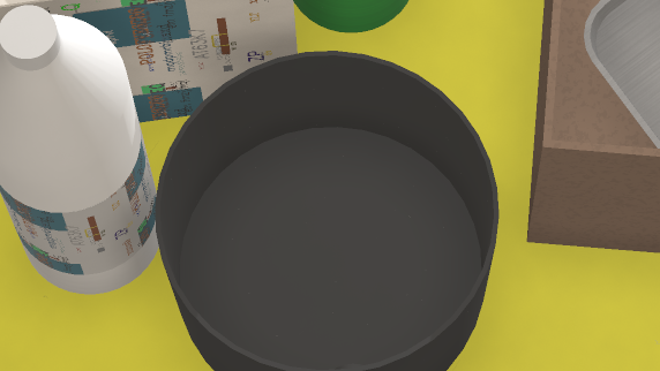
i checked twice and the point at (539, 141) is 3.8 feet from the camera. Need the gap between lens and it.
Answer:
3.8 feet
